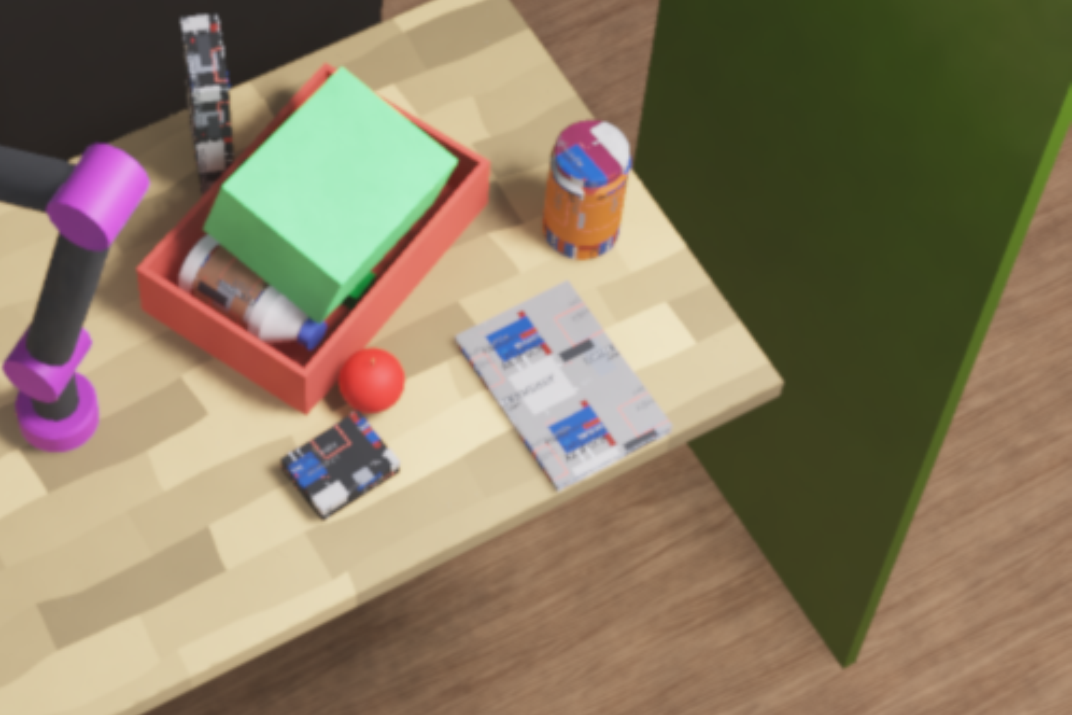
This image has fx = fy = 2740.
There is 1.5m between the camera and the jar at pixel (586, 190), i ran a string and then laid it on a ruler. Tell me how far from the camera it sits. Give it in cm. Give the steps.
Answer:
Distance from the camera ≈ 150.0 cm (from the question)
So the depth is 150.0 cm.
